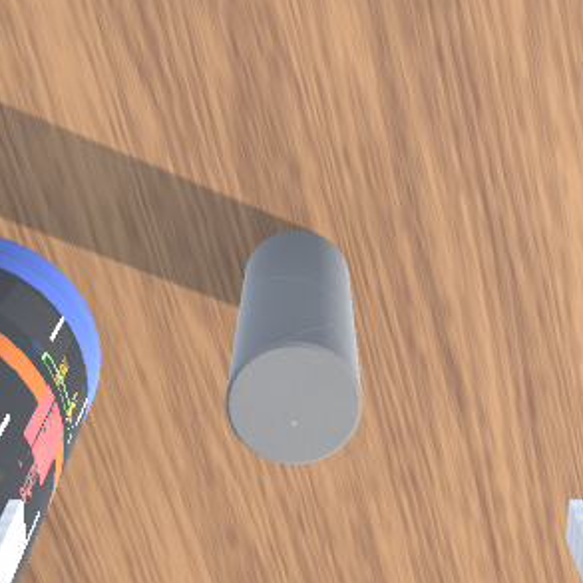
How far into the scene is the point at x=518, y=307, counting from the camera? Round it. The point at x=518, y=307 is at a depth of 0.24 m.
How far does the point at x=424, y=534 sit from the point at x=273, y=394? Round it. Going straight from the point at x=273, y=394 to the point at x=424, y=534 covers 0.1 m.
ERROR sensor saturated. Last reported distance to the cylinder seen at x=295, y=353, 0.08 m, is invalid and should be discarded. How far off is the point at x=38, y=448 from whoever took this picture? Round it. The point at x=38, y=448 is at a depth of 0.19 m.
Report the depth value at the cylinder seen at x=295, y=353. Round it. Measured from the camera, the cylinder seen at x=295, y=353 is 0.18 m away.
